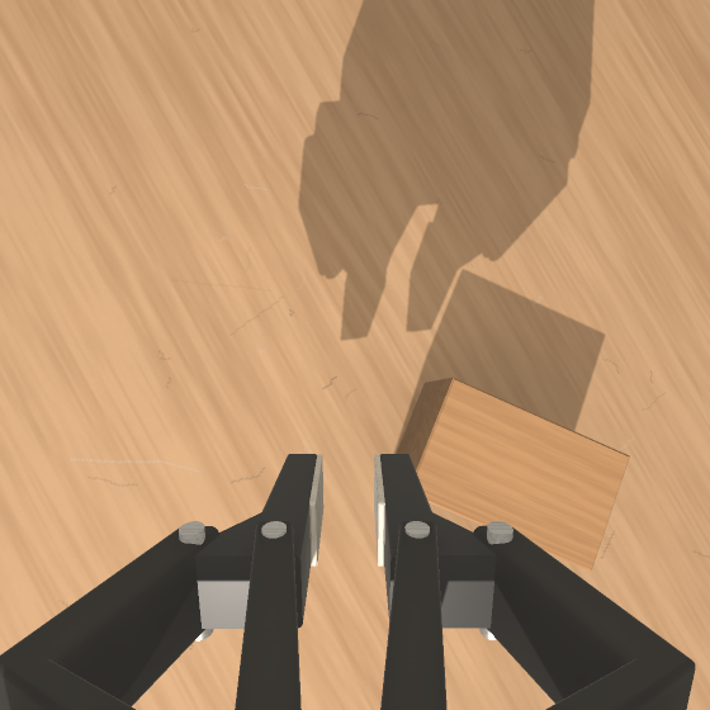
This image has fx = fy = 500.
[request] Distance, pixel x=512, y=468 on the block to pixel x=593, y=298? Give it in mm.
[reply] approximately 85mm
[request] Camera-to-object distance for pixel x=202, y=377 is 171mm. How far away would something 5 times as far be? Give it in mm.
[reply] 855mm
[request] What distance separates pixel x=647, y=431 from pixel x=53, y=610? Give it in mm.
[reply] approximately 215mm
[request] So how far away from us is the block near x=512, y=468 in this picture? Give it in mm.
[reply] approximately 145mm
